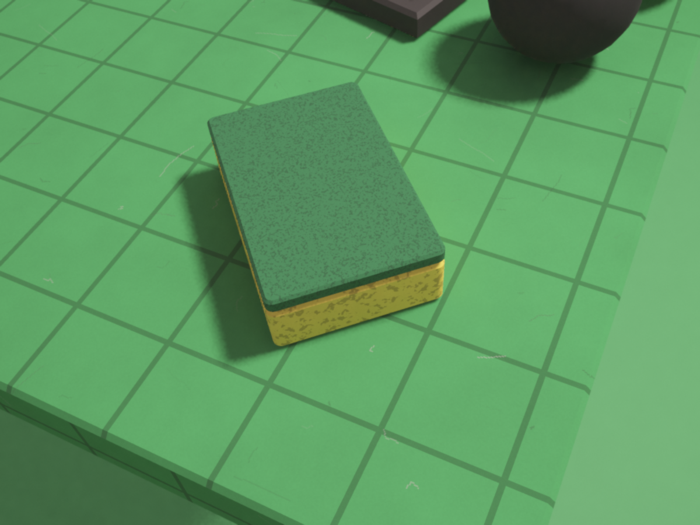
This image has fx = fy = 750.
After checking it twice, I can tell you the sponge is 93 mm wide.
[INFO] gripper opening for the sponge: 93 mm
